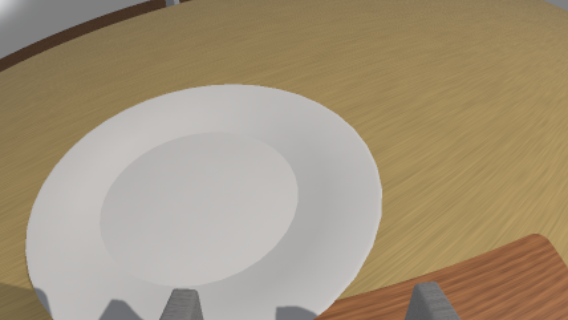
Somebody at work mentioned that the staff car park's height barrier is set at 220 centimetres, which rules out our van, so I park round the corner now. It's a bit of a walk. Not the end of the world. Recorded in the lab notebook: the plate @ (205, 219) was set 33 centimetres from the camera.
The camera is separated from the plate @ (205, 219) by 33 centimetres.
